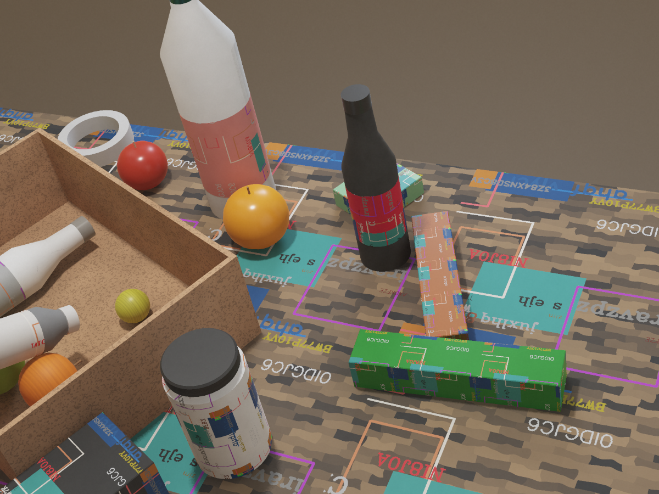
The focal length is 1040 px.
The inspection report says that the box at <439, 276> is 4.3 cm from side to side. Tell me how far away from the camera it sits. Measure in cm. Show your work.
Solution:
Real span ≈ 4.3 cm (as stated)
Endpoints: (419, 281), (458, 275)
Span in the image = √((458 - 419)² + (281 - 275)²) = 39 px
Distance = focal length · real span / span in the image = 1040 · 4.3 / 39 = 114.7 cm
